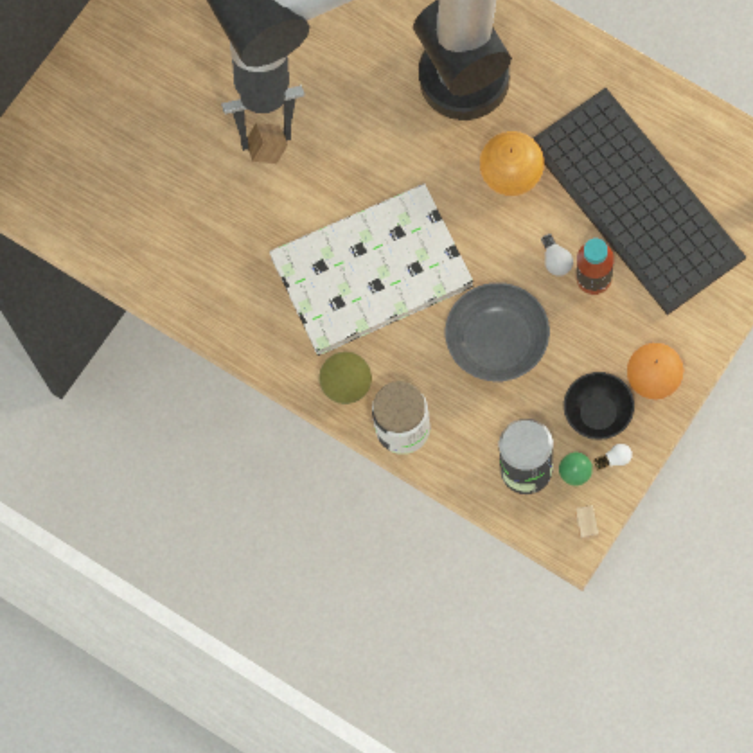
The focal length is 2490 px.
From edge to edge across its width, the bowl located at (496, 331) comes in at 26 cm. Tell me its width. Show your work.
True size ≈ 26.0 cm (as stated)
So the width is 26.0 cm.
